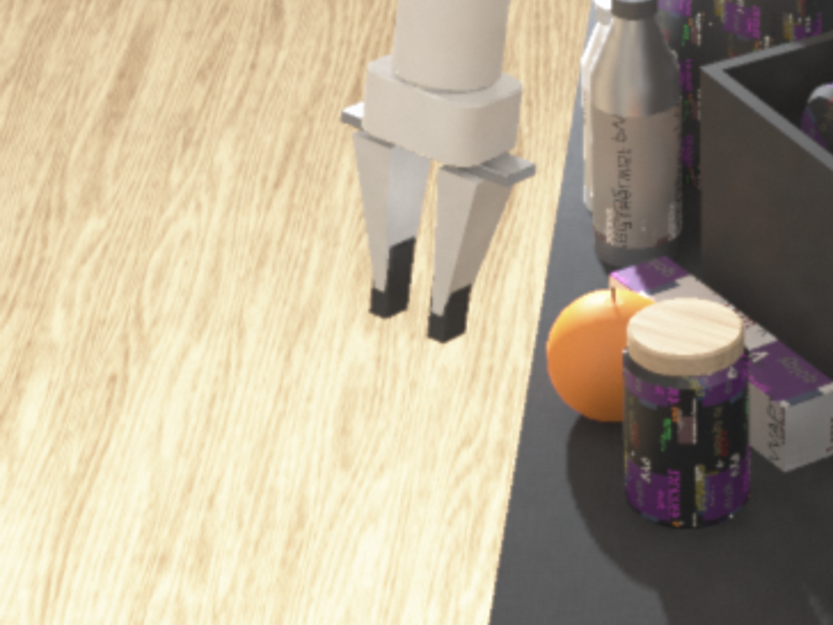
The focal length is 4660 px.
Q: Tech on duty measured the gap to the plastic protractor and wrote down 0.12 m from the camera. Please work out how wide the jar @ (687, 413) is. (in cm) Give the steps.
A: Depth ≈ 269.2 cm
Edge pixels: (625, 413), (749, 413)
Apparent size = 749 - 625 = 124 px
Actual size = depth * apparent size / focal length = 269.2 * 124 / 4660 = 7.2 cm
